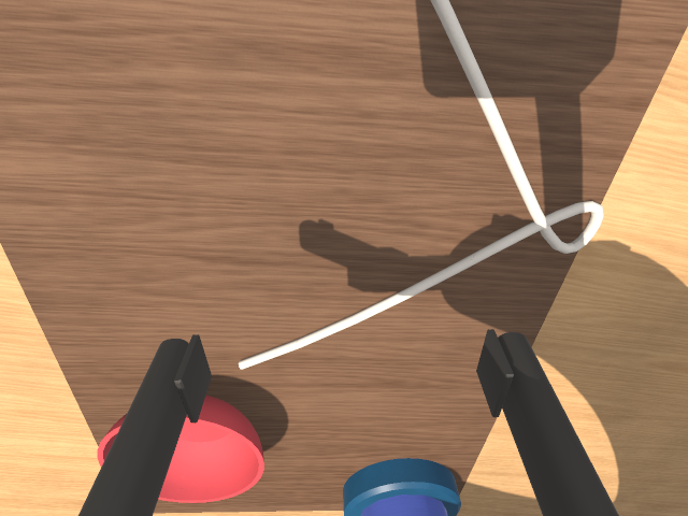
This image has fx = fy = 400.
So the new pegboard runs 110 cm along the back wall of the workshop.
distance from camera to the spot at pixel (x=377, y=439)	28.1 cm
